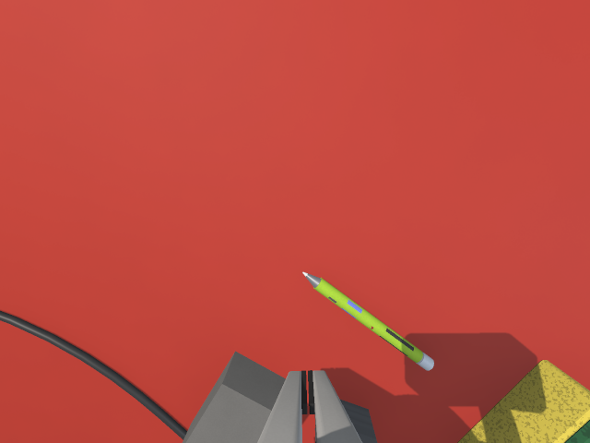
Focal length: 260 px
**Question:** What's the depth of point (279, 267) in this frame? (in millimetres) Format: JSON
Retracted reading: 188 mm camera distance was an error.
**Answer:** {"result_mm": 153}

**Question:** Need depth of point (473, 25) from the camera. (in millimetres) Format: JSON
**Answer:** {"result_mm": 128}

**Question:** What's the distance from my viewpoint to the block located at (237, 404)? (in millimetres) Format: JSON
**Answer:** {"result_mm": 139}

